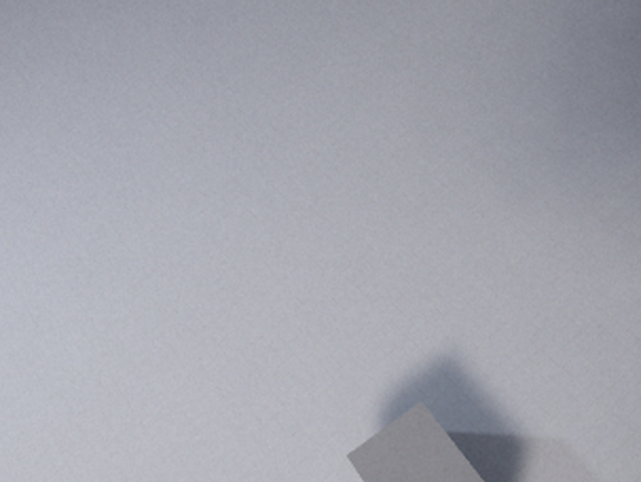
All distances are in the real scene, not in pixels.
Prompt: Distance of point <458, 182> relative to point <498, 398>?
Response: 17 cm

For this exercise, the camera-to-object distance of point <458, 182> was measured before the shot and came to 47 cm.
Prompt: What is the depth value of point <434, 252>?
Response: 44 cm

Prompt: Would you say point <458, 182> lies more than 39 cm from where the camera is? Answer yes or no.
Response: yes

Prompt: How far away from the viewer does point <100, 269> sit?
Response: 51 cm

